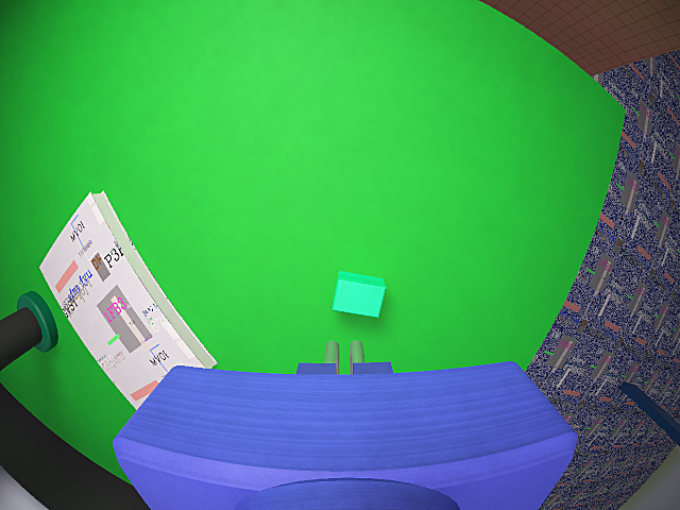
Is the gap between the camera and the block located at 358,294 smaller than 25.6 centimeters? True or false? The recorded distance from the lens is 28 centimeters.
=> false
